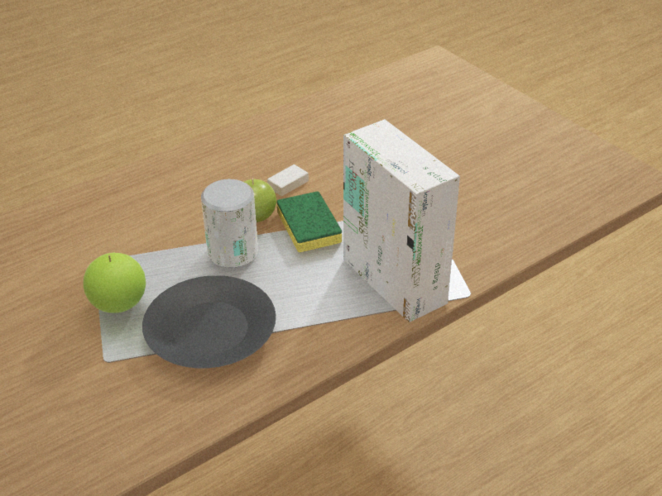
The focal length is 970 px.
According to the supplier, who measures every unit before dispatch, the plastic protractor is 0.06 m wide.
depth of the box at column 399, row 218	1.22 m.
